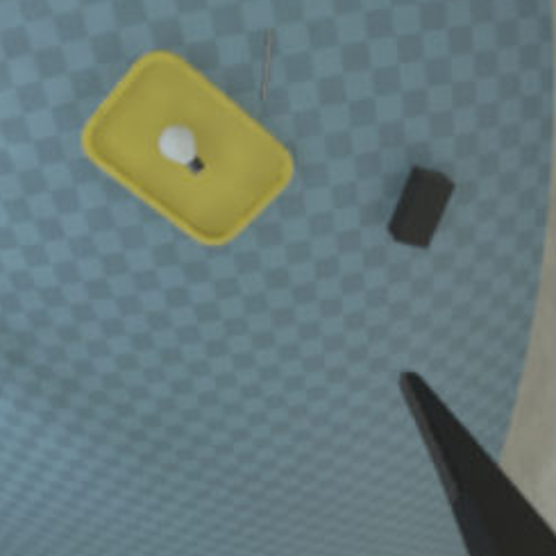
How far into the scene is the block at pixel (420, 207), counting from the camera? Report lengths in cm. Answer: About 42.1 centimeters
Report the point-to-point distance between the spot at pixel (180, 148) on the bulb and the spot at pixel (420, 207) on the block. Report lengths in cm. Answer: About 19.7 centimeters
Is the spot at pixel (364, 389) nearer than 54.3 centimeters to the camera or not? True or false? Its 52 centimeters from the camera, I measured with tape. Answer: True
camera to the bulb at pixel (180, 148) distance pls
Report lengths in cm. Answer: About 33.4 centimeters
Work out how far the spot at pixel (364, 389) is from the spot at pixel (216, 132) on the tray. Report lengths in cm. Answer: About 29.6 centimeters
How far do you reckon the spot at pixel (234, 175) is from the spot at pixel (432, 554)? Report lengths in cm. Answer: About 72.7 centimeters
